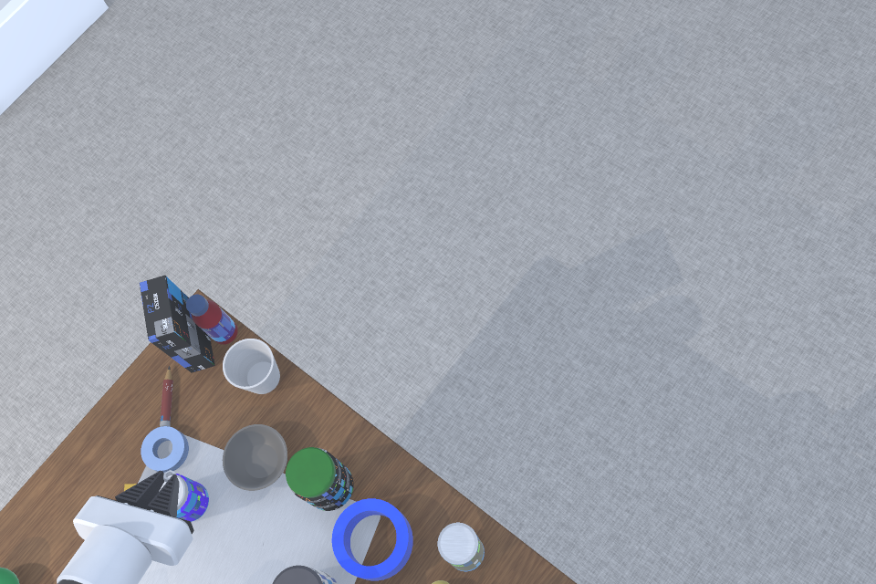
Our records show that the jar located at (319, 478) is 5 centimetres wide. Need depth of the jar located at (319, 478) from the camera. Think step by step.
Actual size = 5.0 cm (given)
Endpoints: (302, 499), (336, 459)
Apparent size = sqrt((336 - 302)**2 + (499 - 459)**2) = 52 px
Focal length ~ 900 px
Depth = focal length * actual size / apparent size = 900 * 5.0 / 52 = 86.5 cm
